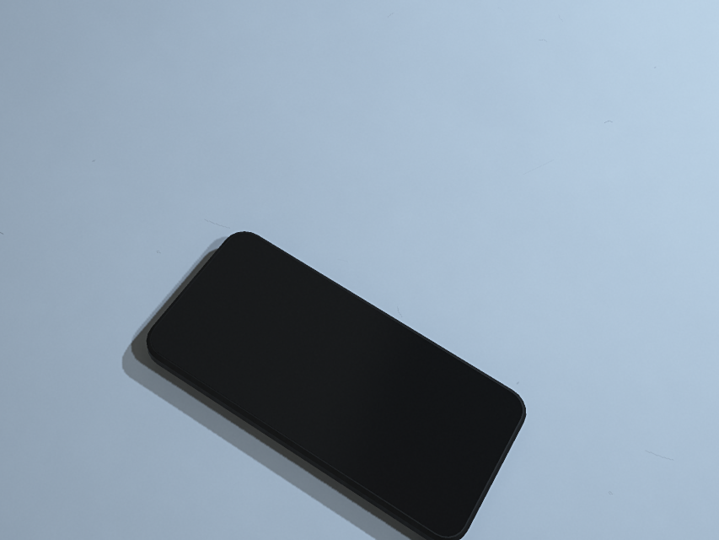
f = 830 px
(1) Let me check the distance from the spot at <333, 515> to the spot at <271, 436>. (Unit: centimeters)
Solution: 3.7 cm
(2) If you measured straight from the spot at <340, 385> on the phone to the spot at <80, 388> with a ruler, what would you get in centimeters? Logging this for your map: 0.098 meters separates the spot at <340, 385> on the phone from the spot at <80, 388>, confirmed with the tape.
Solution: 9.8 cm
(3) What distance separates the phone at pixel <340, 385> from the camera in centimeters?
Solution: 31.8 cm
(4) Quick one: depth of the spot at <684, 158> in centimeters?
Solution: 41.1 cm
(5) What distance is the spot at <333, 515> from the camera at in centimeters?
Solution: 30.2 cm
